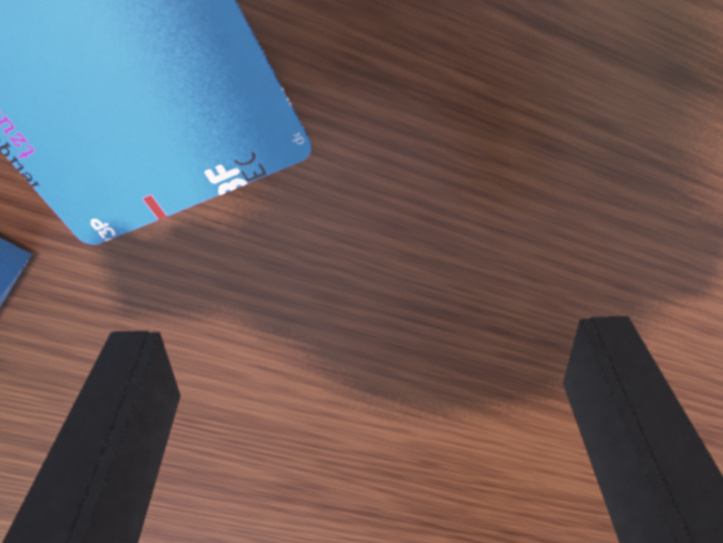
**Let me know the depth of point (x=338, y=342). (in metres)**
0.146 m

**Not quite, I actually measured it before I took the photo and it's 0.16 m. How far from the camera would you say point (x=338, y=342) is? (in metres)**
0.16 m

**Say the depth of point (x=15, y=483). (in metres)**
0.198 m

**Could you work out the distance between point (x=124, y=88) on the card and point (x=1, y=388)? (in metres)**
0.102 m

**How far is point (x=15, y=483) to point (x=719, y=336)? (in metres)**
0.218 m

